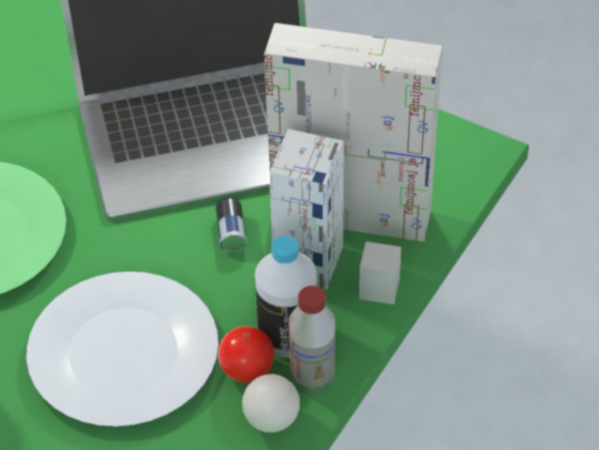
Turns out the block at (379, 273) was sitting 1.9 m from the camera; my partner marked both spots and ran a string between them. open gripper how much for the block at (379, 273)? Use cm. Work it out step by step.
Depth = 190.0 cm (as stated)
Opposite edges: (359, 269), (399, 276)
Apparent size = √((399 − 359)² + (276 − 269)²) = 41 px
Focal length ≈ 1620 px
Actual size = depth × apparent size / focal length = 190.0 × 41 / 1620 = 4.8 cm
